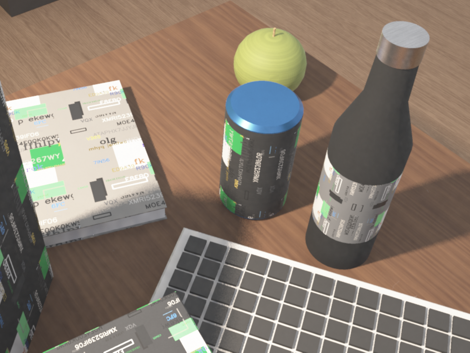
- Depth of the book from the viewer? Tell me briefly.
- Maybe 60 centimetres.
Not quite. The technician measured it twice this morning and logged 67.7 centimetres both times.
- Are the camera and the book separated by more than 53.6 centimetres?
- yes
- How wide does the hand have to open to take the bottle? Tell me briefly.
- 6.6 centimetres
